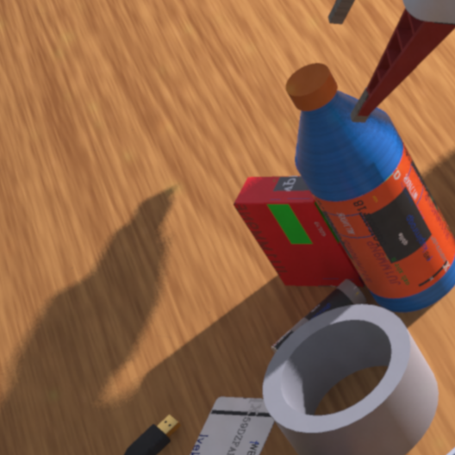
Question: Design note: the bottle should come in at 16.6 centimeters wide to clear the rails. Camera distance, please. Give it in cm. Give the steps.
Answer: Real size ≈ 6.7 cm
Edge pixels: (322, 210), (412, 160)
Apparent size = √((412 - 322)² + (210 - 160)²) = 103 px
Focal length ≈ 1640 px
Depth = focal length × real size / apparent size = 1640 × 6.7 / 103 = 106.7 cm
